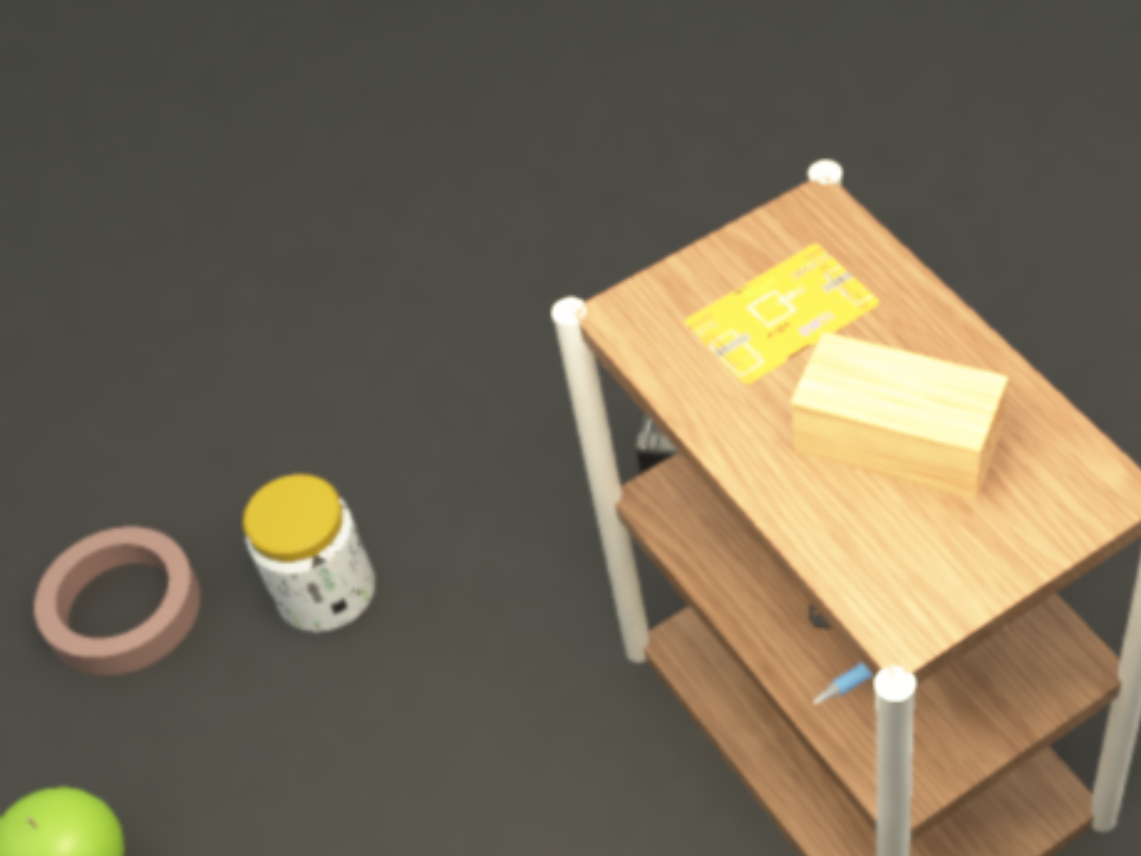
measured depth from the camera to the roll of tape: 1.273 m
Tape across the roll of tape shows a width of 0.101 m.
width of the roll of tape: 0.101 m
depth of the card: 0.95 m
